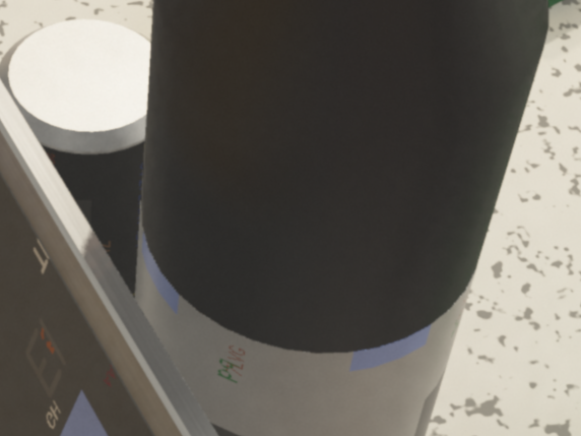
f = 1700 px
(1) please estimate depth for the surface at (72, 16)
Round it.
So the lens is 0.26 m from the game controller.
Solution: The distance from the camera to the surface at (72, 16) is 0.7 m.
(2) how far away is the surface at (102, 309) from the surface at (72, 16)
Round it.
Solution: From the surface at (72, 16) to the surface at (102, 309) it is 0.35 m.
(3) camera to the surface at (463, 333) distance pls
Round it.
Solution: Seen from the camera, the surface at (463, 333) lies at a depth of 0.61 m.
